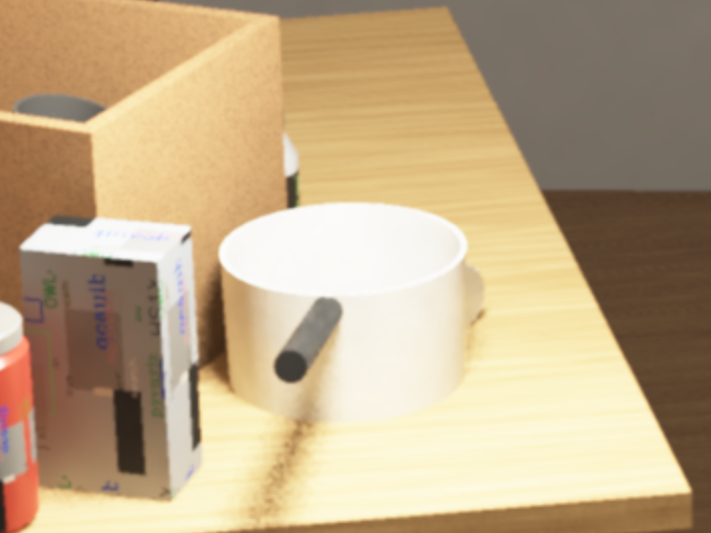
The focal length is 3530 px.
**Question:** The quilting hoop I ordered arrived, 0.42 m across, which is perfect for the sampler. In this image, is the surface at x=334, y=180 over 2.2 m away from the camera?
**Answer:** yes

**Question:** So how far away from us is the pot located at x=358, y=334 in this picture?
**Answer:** 2.37 m

